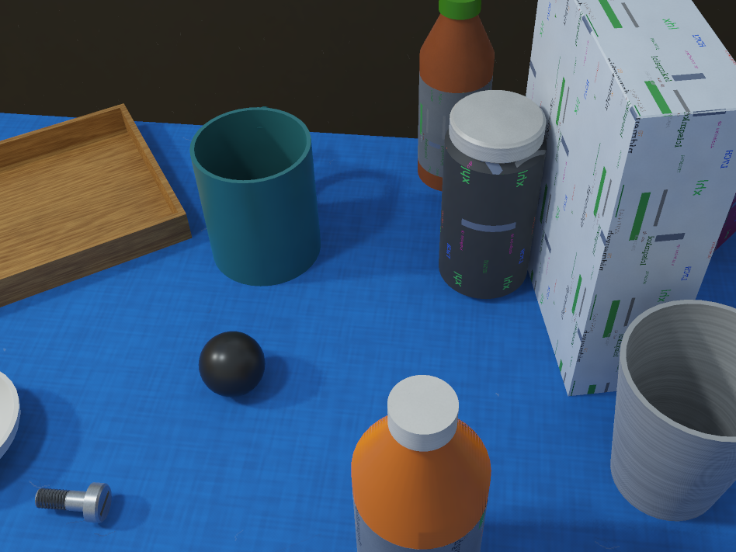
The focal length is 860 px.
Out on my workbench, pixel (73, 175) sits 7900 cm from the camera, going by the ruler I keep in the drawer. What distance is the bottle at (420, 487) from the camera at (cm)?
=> 37 cm
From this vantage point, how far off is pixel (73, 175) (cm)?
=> That 7900 cm doesn't fit this picture. I'd estimate 72.3 cm.
